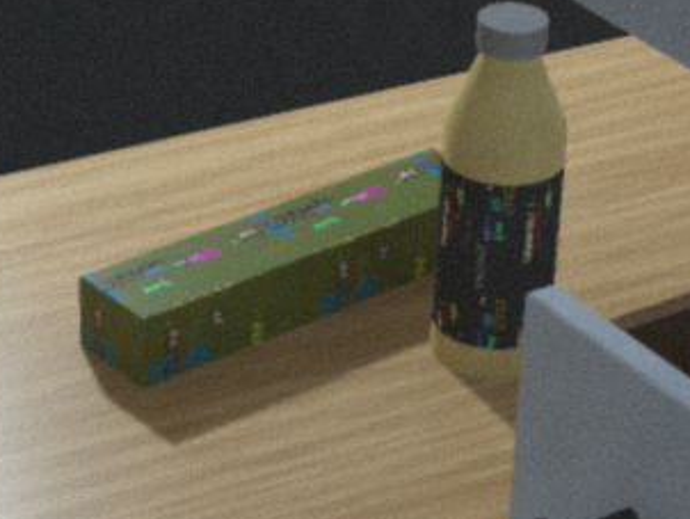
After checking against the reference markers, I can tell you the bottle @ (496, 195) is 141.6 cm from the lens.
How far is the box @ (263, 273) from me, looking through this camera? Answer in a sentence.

The camera sees the box @ (263, 273) at a depth of 146.9 cm.

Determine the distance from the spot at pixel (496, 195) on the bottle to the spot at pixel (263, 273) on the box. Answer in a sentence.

The 3D distance between the spot at pixel (496, 195) on the bottle and the spot at pixel (263, 273) on the box comes to 12.9 cm.

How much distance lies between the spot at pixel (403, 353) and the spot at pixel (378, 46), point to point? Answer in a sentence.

A straight line from the spot at pixel (403, 353) to the spot at pixel (378, 46) would be 240.7 cm long.

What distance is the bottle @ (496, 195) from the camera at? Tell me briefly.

Measured from the camera, the bottle @ (496, 195) is 141.6 cm away.

